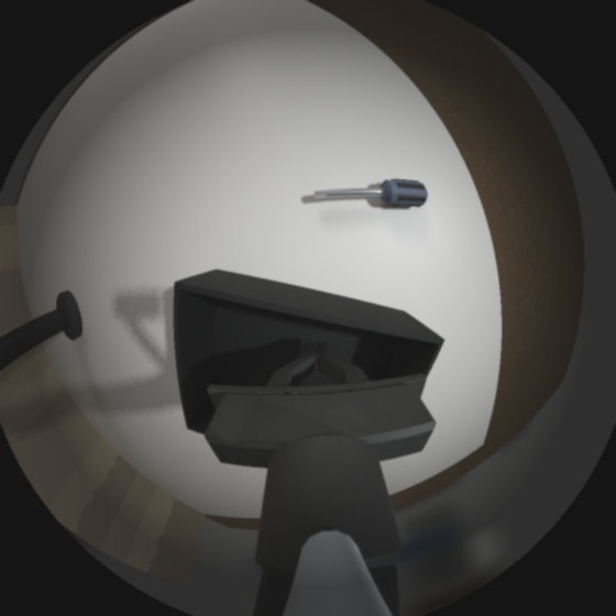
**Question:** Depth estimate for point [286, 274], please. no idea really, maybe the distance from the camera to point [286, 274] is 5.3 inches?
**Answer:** 7.4 inches

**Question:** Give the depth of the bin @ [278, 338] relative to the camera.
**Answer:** 7.9 inches

